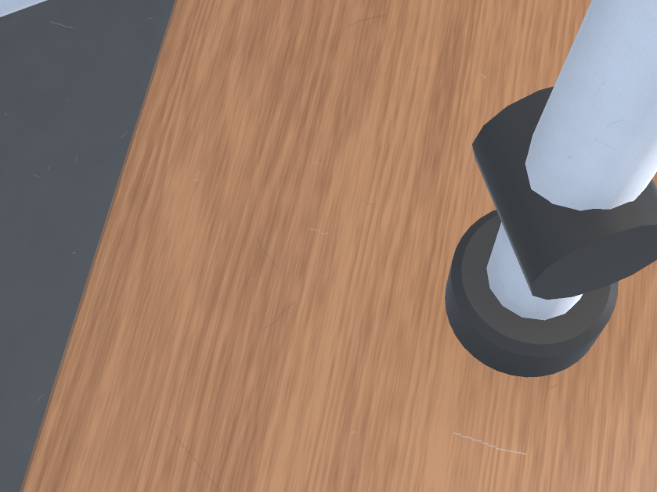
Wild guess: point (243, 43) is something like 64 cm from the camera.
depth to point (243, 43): 53.6 cm
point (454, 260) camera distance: 45.1 cm
